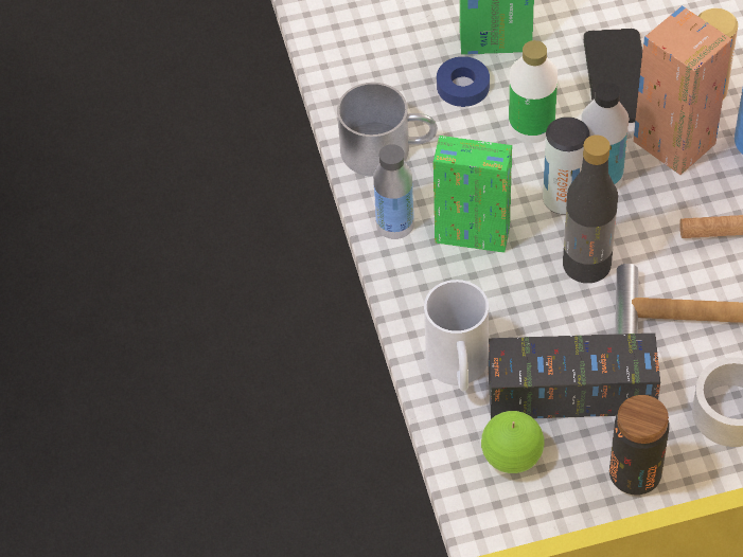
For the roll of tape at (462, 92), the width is 0.07m.
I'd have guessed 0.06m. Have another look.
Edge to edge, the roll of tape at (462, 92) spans 0.07m.
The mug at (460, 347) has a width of 0.07m.
